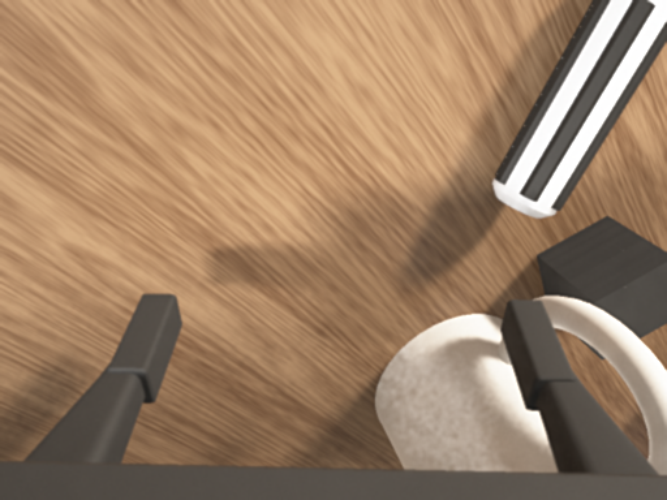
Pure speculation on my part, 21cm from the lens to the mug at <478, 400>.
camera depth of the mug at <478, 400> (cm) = 18
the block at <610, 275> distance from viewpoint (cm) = 18
